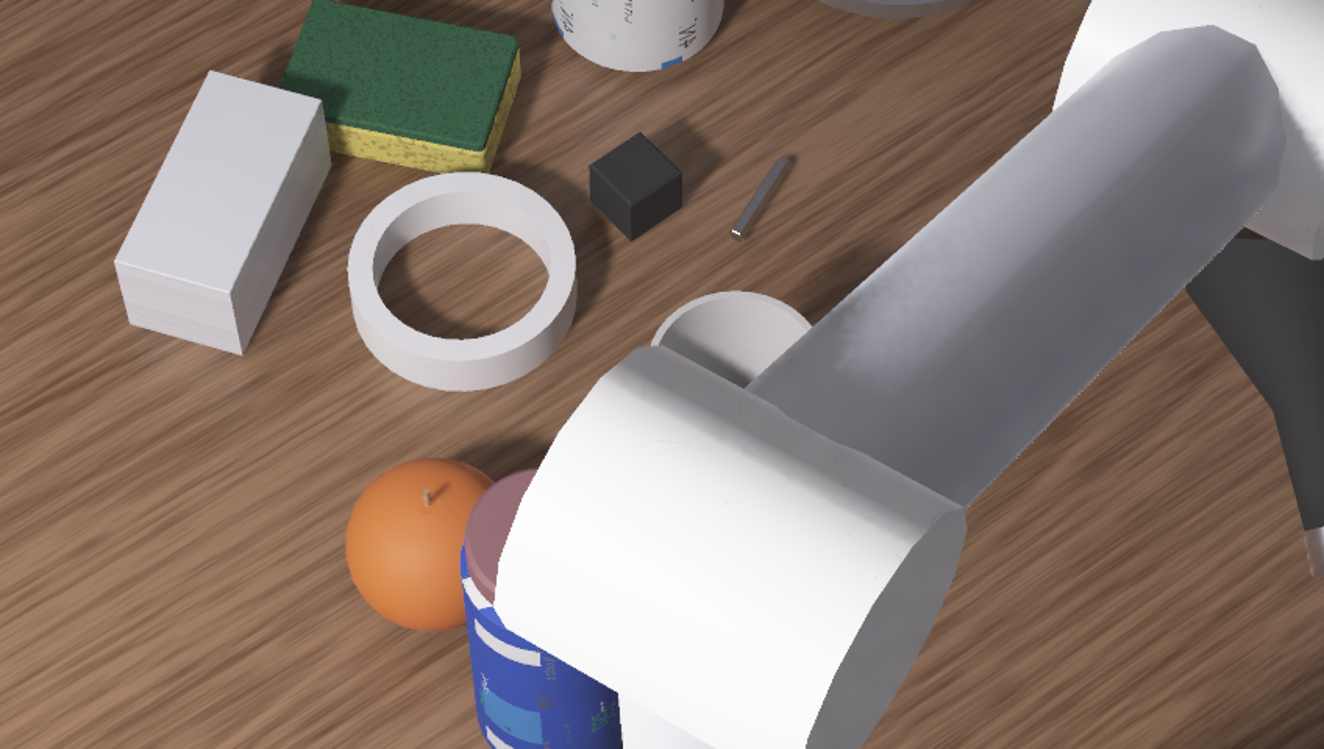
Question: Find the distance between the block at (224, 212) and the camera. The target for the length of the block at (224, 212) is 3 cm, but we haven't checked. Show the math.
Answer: Actual size ~ 11.6 cm
Edge pixels: (166, 333), (280, 89)
Size in the image = sqrt((280 - 166)**2 + (333 - 89)**2) = 269 px
Focal length ~ 3360 px
Distance from the camera = focal length * actual size / size in the image = 3360 * 11.6 / 269 = 144.9 cm
